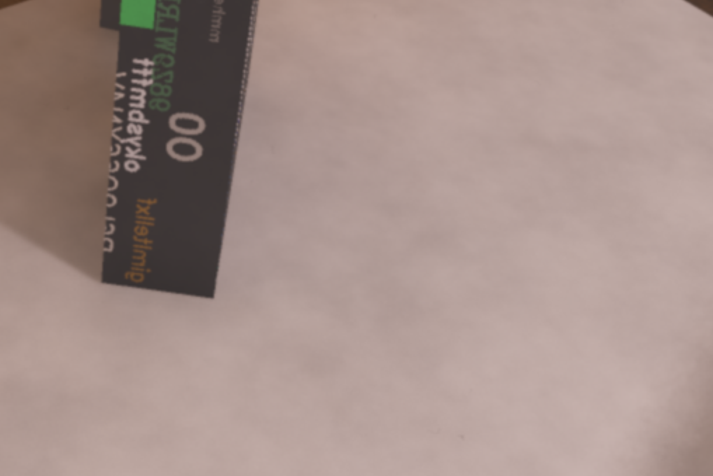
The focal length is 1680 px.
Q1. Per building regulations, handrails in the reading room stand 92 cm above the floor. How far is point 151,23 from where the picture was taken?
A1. about 68.4 cm

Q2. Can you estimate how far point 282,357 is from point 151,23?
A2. about 16.4 cm

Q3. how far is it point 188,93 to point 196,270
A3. about 9.7 cm

